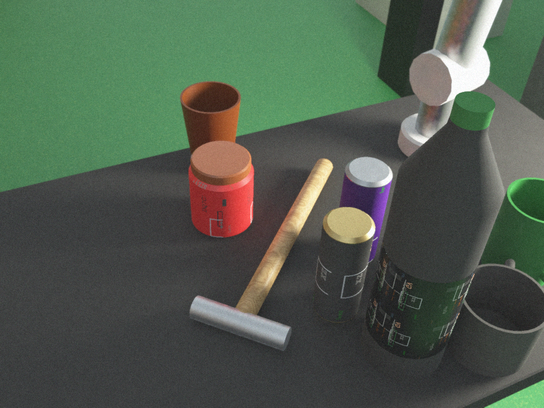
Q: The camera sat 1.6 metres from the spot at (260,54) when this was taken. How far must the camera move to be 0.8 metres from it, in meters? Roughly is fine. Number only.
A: 0.8
